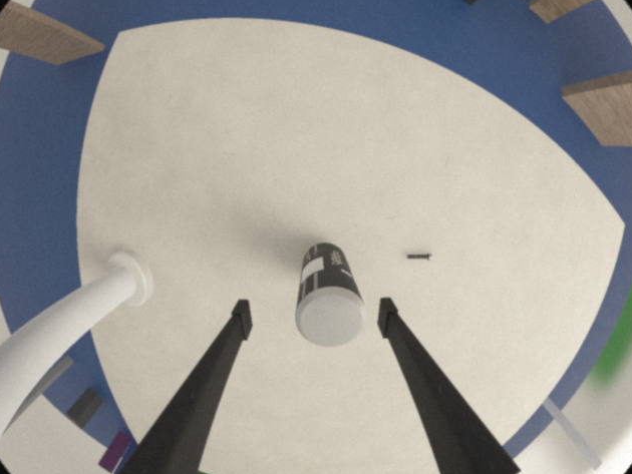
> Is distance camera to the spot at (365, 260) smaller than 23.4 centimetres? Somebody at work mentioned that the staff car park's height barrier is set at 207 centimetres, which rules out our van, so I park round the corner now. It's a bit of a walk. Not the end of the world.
No.
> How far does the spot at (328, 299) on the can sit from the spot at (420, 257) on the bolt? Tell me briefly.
About 17.9 centimetres apart.
